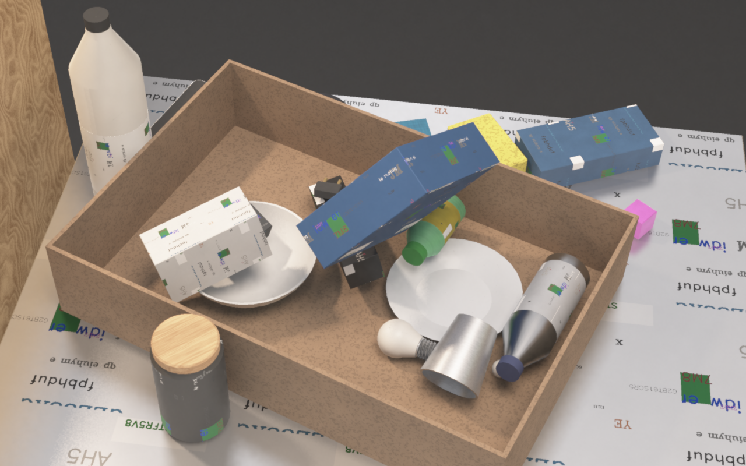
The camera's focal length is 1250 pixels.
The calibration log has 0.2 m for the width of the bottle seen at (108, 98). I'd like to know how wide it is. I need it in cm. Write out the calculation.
Physical span = 20.0 cm (from the question)
Answer: 20.0 cm
